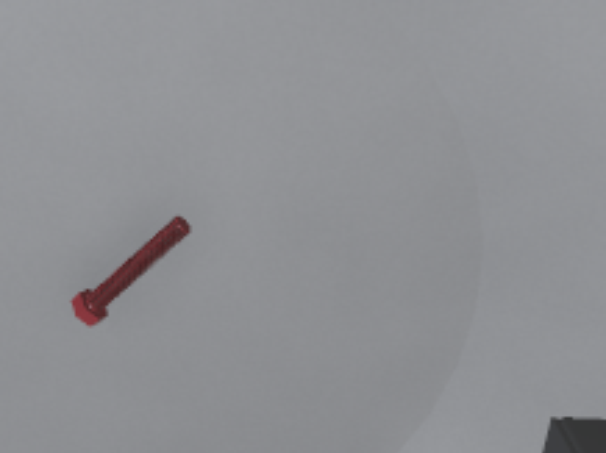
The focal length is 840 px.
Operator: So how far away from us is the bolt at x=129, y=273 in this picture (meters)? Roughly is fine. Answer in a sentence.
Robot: The range from the camera to the bolt at x=129, y=273 is 0.11 meters.
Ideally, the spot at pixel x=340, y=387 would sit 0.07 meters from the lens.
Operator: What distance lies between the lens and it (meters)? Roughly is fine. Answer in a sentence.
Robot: In camera coordinates, the spot at pixel x=340, y=387 has a depth of 0.13 meters.
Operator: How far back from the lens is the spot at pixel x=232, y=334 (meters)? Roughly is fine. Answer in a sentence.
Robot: The distance between the lens and the spot at pixel x=232, y=334 is 0.13 meters.
